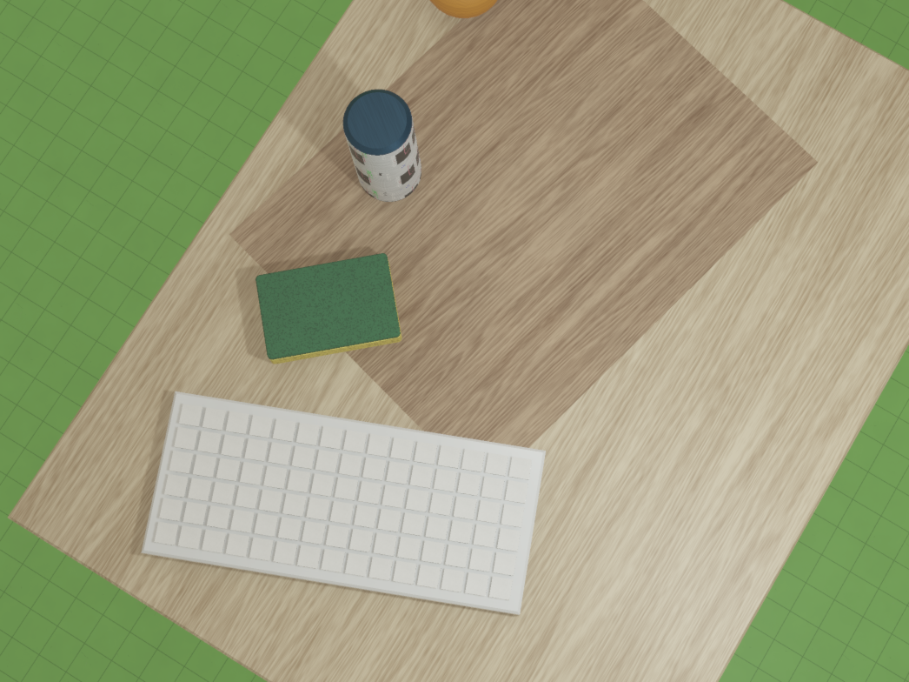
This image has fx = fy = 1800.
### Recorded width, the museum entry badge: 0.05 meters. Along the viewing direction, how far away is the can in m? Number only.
1.4

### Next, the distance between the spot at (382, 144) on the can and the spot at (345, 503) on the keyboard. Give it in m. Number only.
0.3

